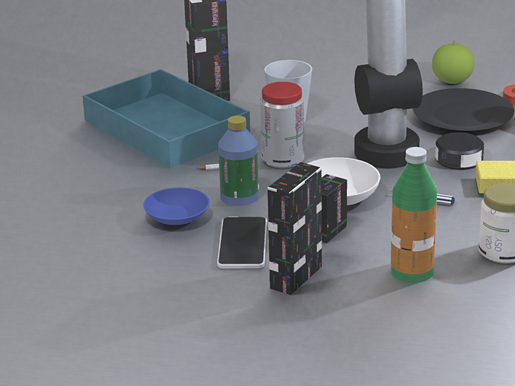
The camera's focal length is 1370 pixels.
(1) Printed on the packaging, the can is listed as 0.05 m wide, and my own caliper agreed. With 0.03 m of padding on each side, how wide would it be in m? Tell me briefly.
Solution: That comes to 0.11 m.
